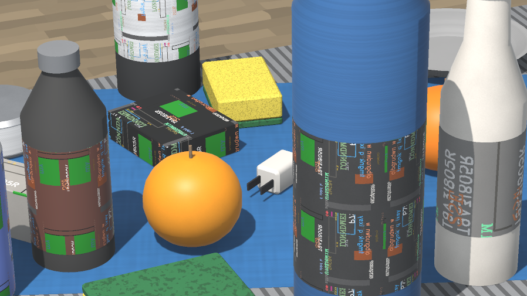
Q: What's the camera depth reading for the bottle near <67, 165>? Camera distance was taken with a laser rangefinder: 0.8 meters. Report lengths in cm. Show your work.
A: Depth ≈ 80.0 cm (as stated)
Answer: 80.0 cm
